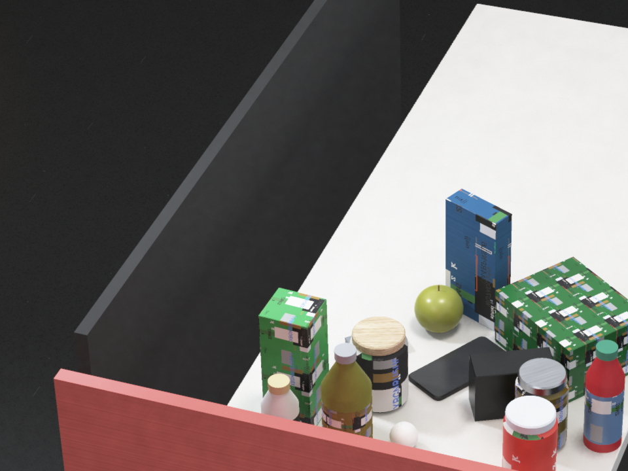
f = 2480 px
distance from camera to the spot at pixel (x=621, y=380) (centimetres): 337
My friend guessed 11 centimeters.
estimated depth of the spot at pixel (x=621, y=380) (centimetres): 337
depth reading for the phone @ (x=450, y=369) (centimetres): 358
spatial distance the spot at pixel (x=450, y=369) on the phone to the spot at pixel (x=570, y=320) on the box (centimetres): 19
